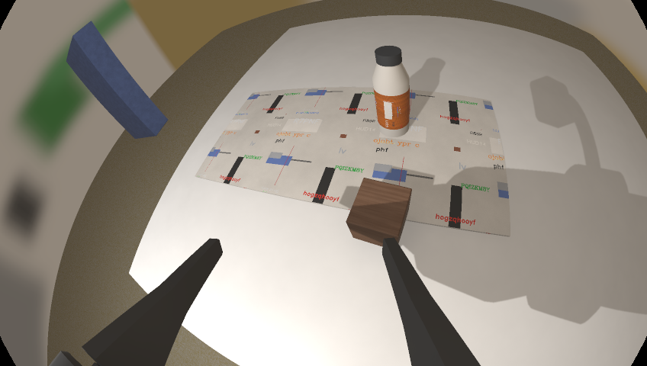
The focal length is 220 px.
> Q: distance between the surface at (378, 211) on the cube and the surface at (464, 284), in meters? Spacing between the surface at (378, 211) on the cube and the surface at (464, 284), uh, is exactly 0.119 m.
0.119 m
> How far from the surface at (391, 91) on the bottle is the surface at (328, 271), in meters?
0.207 m
